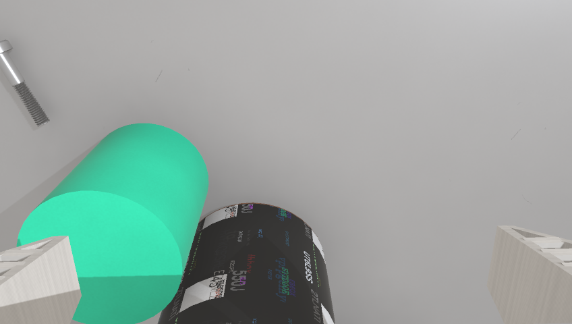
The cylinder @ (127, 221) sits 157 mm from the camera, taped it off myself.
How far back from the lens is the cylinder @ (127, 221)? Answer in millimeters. 157
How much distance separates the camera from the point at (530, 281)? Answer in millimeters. 98
